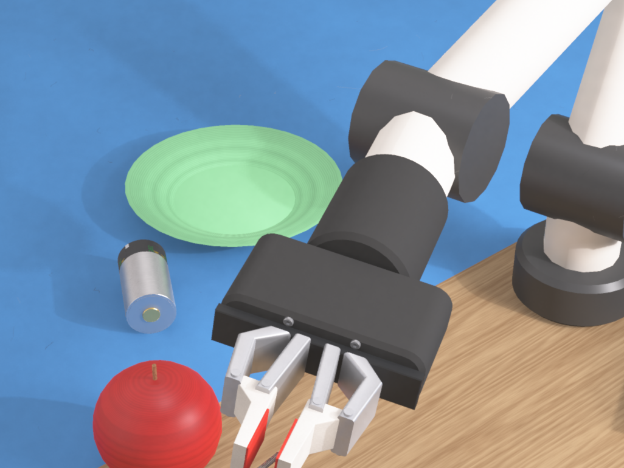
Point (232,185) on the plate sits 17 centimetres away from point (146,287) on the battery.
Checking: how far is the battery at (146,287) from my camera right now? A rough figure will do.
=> It's 97 centimetres away.
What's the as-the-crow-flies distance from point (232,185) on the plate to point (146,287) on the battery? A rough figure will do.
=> It comes to 17 centimetres.
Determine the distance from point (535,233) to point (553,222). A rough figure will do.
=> 4 centimetres
